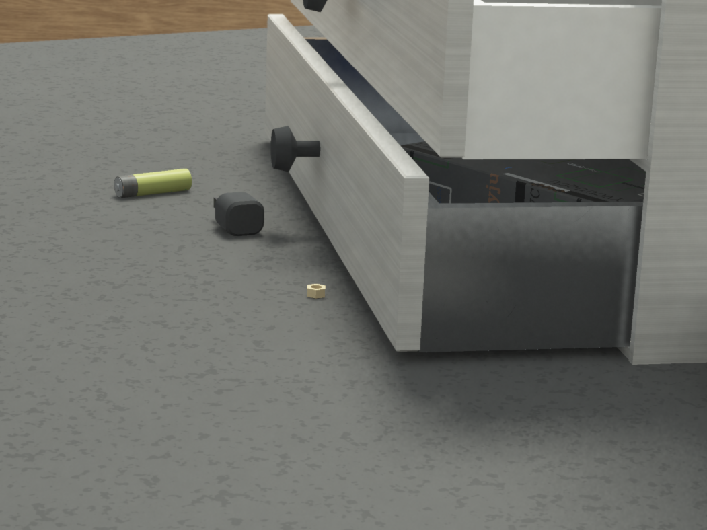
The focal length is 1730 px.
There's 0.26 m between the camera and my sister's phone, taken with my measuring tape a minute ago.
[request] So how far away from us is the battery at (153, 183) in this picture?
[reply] Around 1.123 m.
